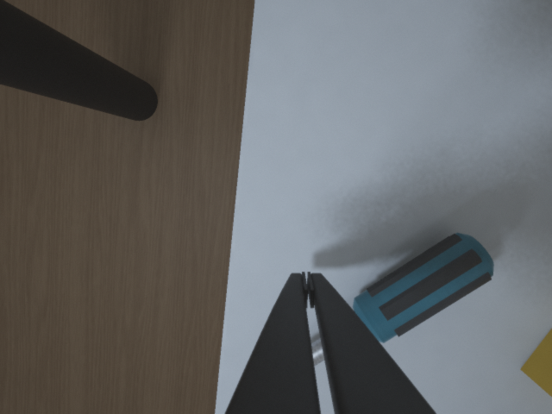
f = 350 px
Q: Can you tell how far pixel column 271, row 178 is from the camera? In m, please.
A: 0.168 m.
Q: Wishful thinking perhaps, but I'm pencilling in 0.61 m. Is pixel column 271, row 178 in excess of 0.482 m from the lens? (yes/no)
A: No.
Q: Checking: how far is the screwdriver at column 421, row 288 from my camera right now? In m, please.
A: 0.149 m.
